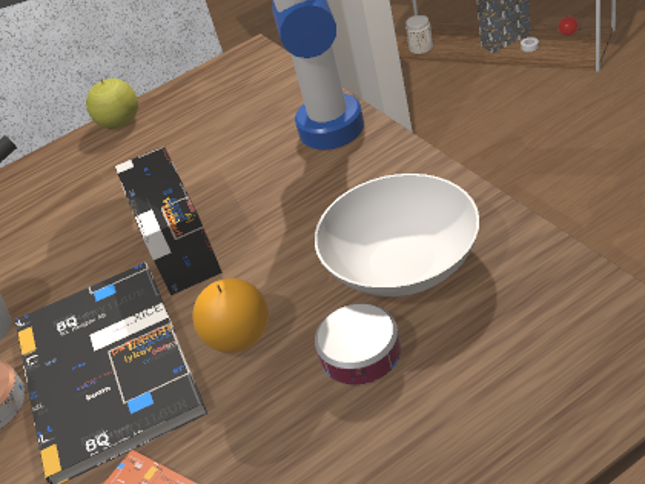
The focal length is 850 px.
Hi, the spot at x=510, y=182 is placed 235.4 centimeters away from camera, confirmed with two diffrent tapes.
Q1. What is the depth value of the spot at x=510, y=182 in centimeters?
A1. Depth: 235.4 centimeters.

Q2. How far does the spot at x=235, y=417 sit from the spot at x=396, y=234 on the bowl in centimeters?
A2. Straight line: 28.9 centimeters.

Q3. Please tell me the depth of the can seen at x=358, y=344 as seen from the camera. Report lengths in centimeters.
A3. Depth: 84 centimeters.

